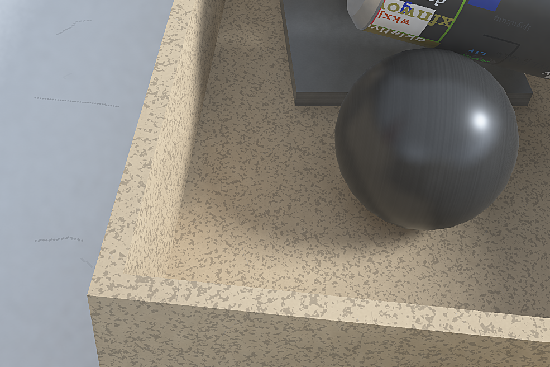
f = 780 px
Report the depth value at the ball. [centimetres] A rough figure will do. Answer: 25 centimetres
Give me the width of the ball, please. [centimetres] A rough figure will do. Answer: 6 centimetres
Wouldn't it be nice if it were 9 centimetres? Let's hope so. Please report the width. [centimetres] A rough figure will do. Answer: 6 centimetres
